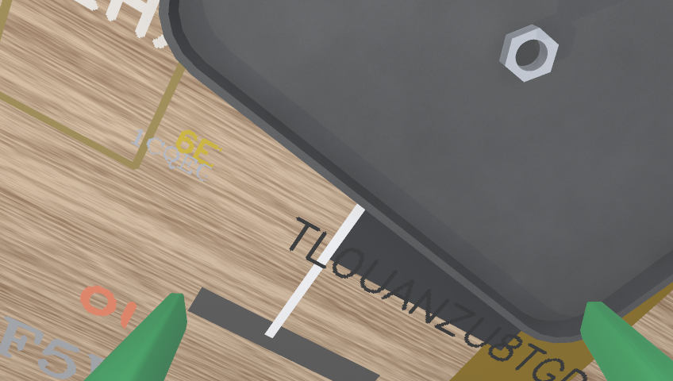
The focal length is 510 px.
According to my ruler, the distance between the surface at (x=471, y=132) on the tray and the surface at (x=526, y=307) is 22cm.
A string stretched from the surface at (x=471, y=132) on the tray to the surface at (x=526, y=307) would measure 22cm.
